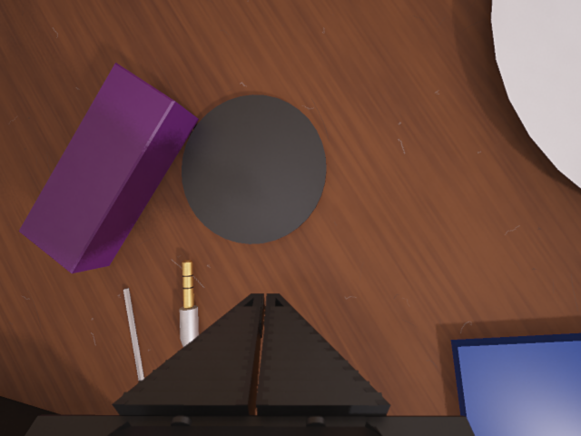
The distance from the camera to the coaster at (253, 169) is 18 cm.
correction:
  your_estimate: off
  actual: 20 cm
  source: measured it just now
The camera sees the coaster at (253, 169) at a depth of 20 cm.
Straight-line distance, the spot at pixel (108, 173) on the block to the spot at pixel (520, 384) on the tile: 29 cm.
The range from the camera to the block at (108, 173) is 18 cm.
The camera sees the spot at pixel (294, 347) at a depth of 11 cm.
